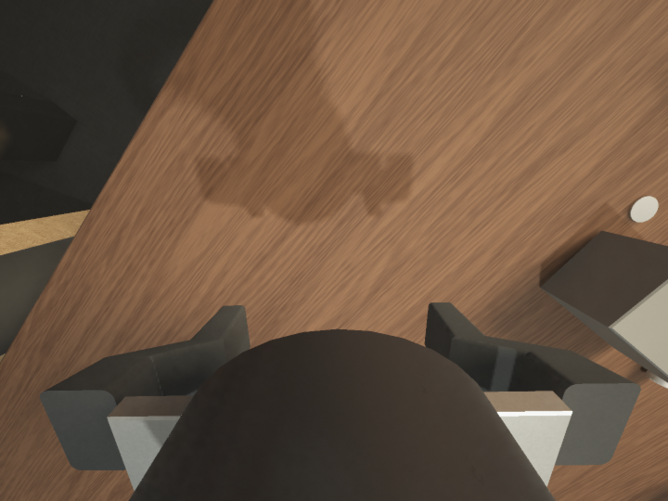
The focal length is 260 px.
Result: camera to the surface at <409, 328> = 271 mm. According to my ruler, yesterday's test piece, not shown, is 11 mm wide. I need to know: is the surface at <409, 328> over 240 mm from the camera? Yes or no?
yes
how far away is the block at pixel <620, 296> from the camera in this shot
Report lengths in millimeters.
196
